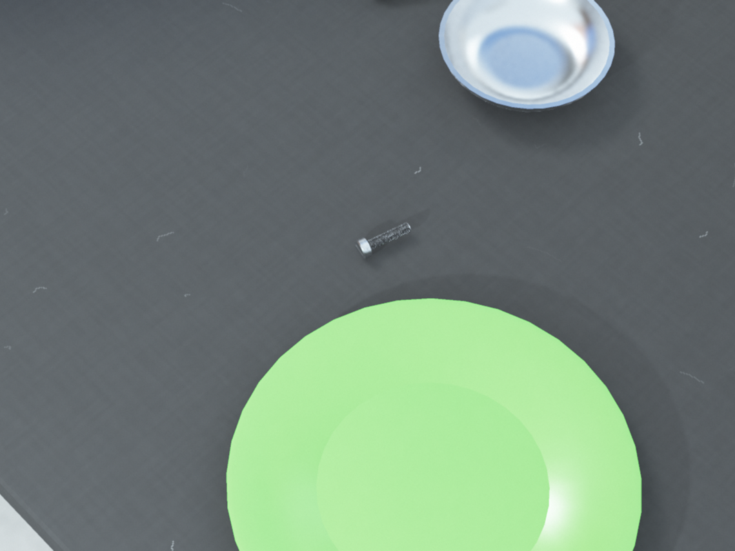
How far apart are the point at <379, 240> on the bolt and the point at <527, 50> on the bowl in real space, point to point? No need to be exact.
0.16 metres

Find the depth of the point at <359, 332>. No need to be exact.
0.8 metres

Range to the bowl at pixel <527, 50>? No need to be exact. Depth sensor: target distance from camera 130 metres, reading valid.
I think there's been a mix-up: it looks like 0.92 metres, not 130 metres.

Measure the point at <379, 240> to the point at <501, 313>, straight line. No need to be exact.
0.08 metres

